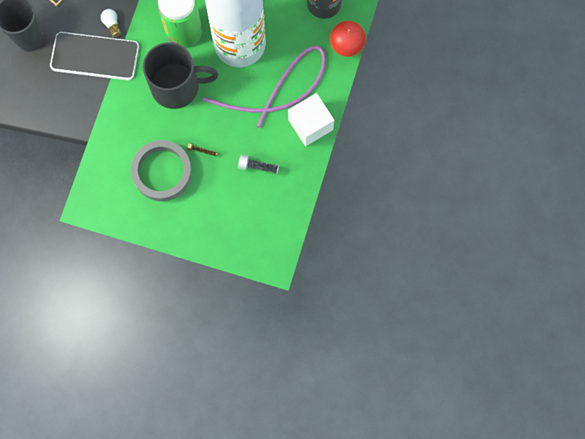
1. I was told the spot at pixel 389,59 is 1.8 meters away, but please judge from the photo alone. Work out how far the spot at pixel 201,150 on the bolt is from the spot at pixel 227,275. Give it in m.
0.6 meters
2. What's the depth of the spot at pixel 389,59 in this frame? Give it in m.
2.5 meters
